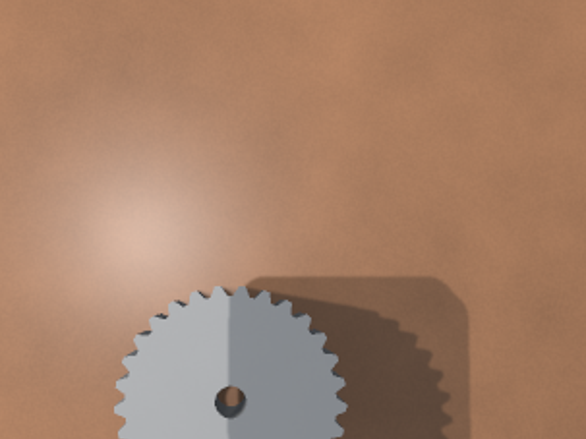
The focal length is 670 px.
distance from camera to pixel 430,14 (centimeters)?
18.2
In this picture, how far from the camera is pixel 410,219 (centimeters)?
17.5
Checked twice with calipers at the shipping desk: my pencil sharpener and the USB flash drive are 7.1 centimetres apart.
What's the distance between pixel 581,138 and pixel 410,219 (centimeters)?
5
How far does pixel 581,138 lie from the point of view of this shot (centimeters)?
18.2
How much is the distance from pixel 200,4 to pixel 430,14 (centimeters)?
6.1
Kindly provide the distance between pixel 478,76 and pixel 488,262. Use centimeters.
4.9
